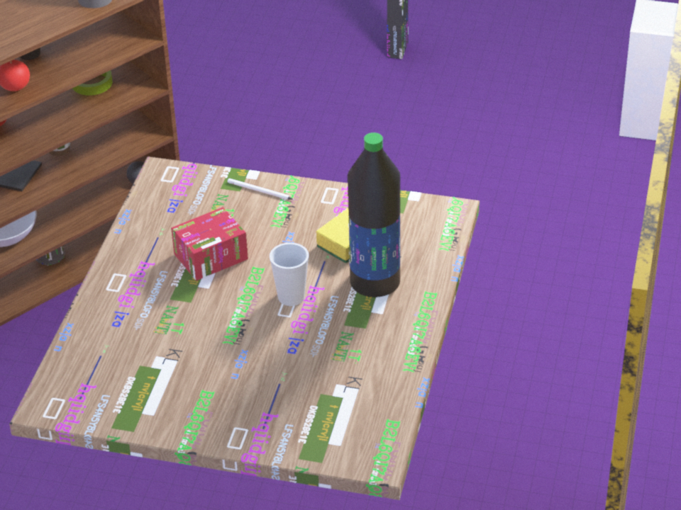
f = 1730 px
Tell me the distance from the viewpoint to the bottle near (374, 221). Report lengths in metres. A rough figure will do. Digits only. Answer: 2.9
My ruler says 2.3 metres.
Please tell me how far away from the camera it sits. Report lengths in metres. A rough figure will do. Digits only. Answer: 2.3
